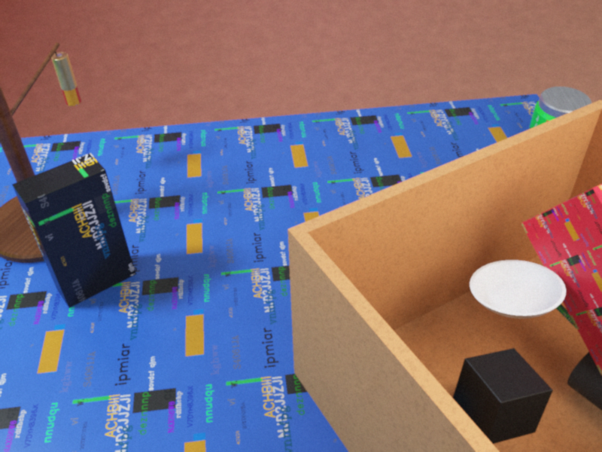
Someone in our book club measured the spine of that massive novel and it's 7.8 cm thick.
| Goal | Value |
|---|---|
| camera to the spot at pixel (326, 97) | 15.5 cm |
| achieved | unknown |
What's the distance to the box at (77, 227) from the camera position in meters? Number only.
0.715
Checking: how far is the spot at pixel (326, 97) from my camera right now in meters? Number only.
2.375
